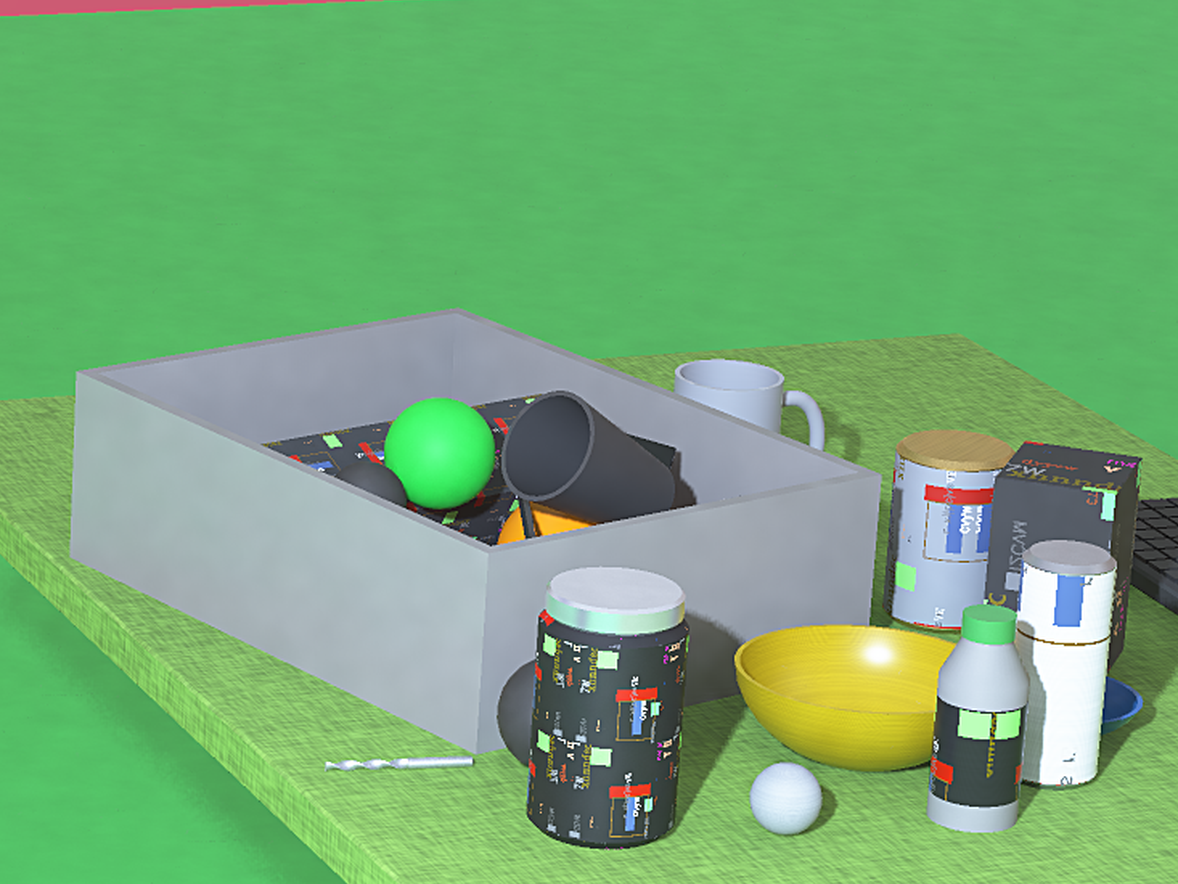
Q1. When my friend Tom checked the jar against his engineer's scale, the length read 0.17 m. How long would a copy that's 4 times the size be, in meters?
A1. 0.68 m.

